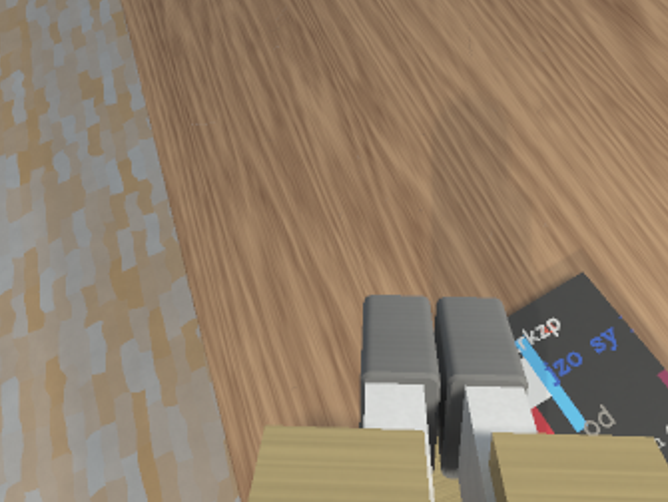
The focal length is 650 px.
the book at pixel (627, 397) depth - 443 mm.
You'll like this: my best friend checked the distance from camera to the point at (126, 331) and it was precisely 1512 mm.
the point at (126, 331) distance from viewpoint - 1512 mm.
